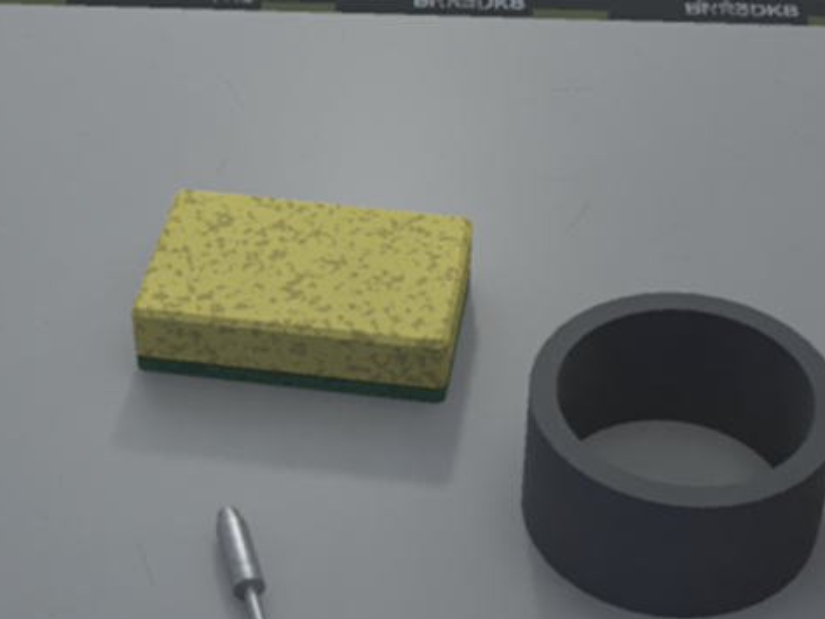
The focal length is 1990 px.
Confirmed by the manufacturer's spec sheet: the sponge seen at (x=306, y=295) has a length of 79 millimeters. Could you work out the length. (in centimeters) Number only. 7.9
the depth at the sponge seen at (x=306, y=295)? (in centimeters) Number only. 48.4
